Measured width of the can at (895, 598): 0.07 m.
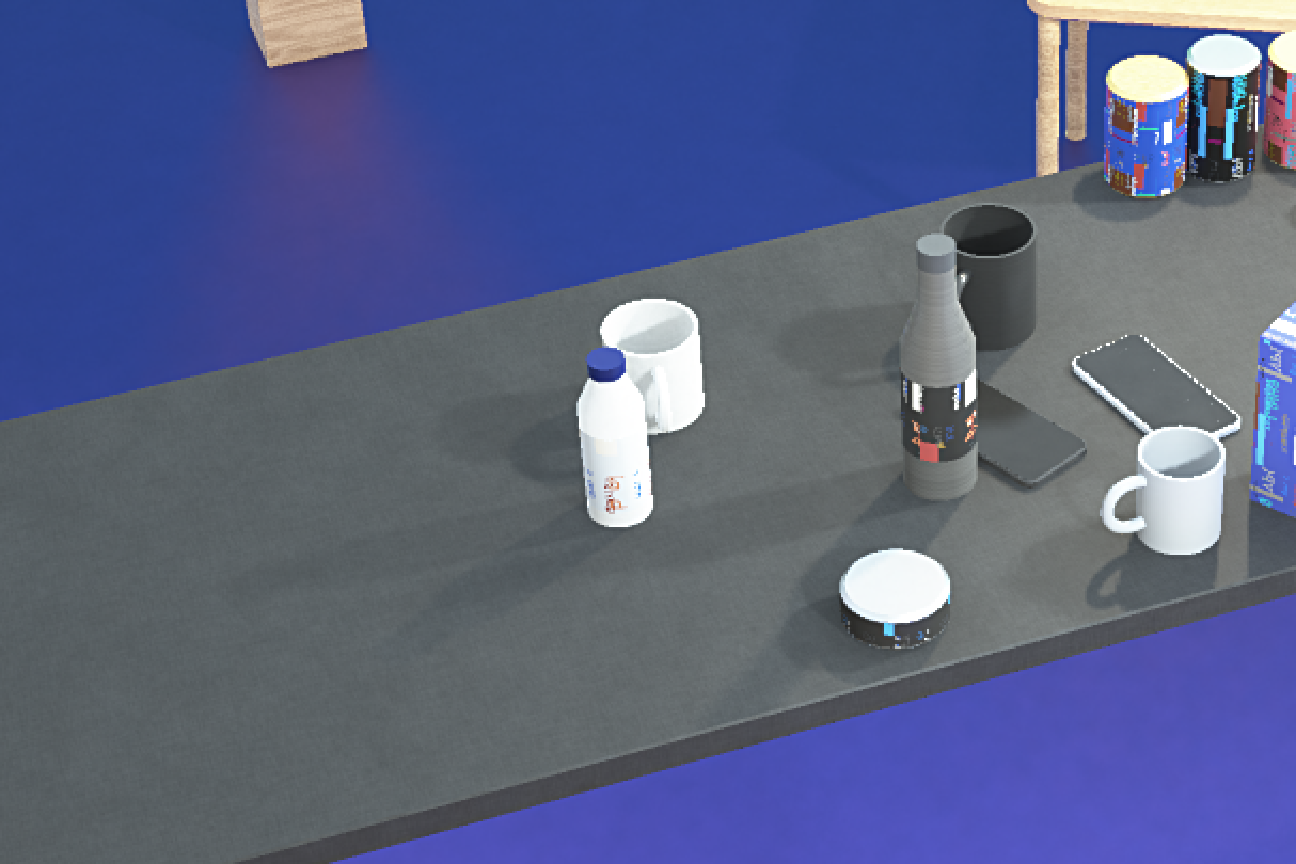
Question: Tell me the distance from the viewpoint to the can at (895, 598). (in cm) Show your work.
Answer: Physical span ≈ 7.0 cm (from the question)
Opposite edges: (840, 599), (949, 599)
Span in pixels = 949 - 840 = 109 px
Focal length ≈ 3290 px
Depth = focal length × physical span / span in pixels = 3290 × 7.0 / 109 = 211.3 cm
